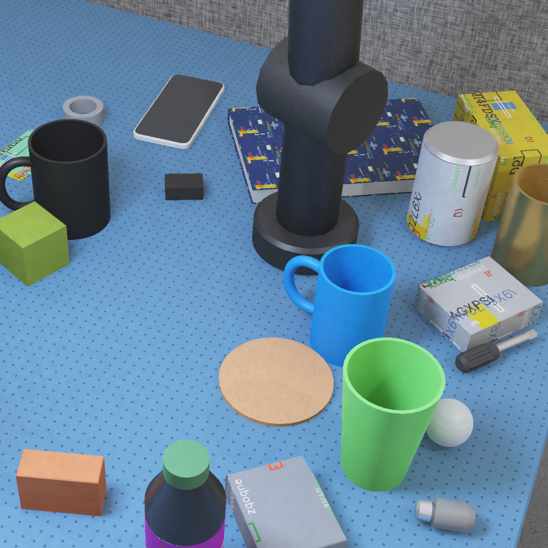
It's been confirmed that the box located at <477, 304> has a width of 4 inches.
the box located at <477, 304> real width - 4 inches
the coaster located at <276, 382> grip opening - 4 inches
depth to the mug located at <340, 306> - 35 inches
